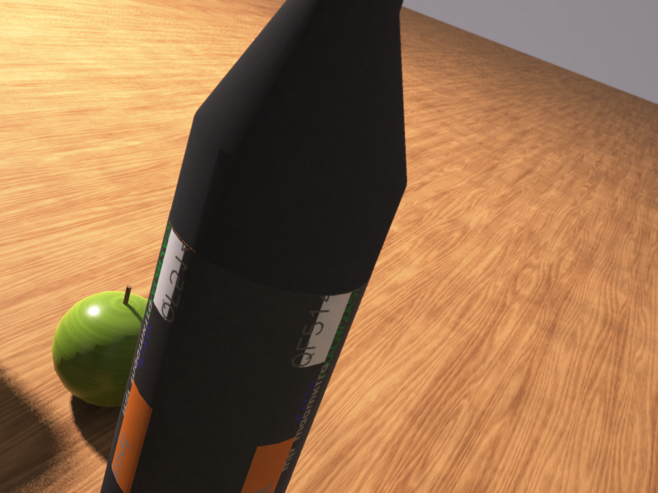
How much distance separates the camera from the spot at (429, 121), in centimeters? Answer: about 132.2 centimeters
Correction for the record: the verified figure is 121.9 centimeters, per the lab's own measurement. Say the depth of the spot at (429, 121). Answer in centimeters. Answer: 121.9 centimeters
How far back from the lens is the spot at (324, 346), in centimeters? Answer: about 21.9 centimeters
